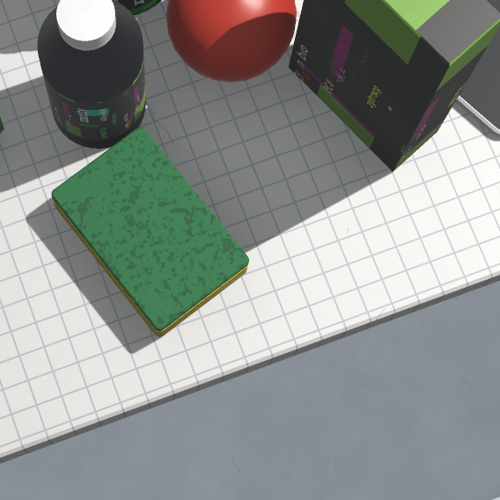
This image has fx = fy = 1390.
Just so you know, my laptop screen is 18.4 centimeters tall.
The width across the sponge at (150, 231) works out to 6.9 centimeters.
